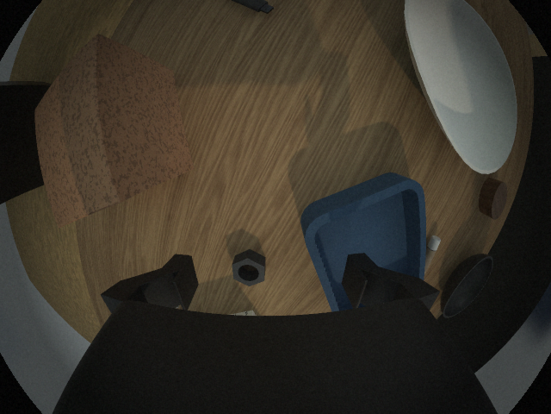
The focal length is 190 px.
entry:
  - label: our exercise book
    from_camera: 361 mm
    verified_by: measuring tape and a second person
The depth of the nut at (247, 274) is 157 mm.
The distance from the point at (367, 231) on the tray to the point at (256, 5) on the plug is 197 mm.
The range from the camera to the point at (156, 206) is 144 mm.
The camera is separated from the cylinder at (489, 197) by 118 mm.
